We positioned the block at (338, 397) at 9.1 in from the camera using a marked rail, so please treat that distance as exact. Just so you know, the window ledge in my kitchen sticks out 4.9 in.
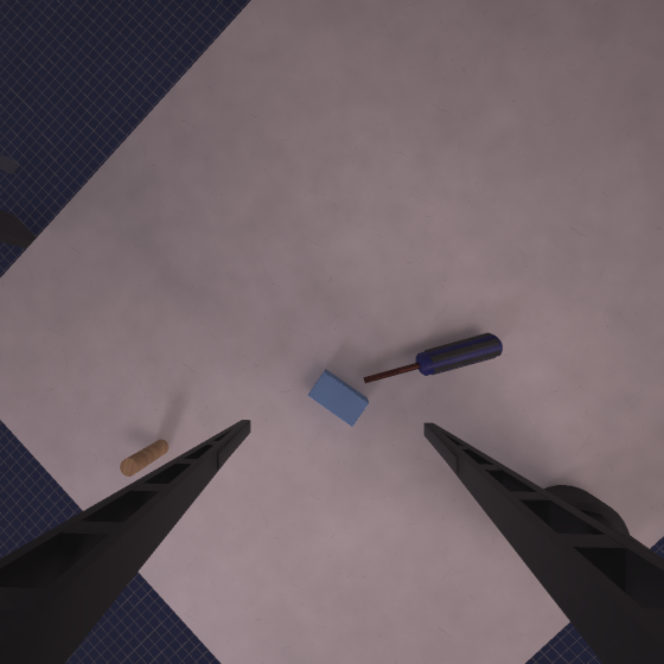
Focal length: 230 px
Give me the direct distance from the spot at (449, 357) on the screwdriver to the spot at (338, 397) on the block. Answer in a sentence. I get 4.5 in.
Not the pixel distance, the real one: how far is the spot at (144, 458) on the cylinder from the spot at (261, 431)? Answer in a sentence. It comes to 4.5 in.
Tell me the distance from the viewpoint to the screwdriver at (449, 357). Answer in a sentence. The depth is 8.7 in.
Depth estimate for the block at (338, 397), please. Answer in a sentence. It's 9.1 in.
